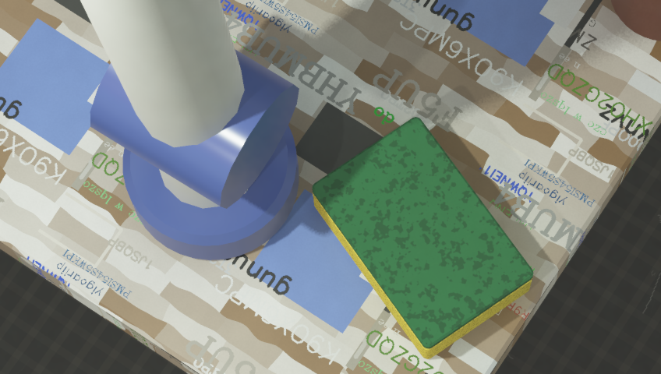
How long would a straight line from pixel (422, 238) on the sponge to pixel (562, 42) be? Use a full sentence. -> In the real scene, pixel (422, 238) on the sponge and pixel (562, 42) are separated by 133 mm, point to point.
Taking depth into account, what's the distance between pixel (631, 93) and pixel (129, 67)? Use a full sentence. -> Pixel (631, 93) and pixel (129, 67) are 333 mm apart.
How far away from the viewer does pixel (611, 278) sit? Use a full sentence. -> The camera depth at pixel (611, 278) is 1726 mm.
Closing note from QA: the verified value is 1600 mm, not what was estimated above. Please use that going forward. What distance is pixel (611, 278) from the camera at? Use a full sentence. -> Along the camera's viewing axis, pixel (611, 278) is 1600 mm out.
